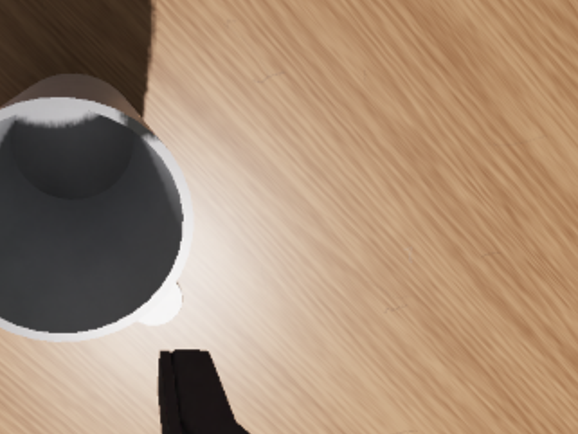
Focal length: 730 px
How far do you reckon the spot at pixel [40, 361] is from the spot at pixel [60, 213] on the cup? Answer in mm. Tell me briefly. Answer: About 81 millimetres.
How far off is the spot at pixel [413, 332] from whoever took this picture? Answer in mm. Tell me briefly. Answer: Looks like 357 millimetres.
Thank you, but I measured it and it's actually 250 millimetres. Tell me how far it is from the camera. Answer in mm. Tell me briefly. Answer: The depth is 250 millimetres.
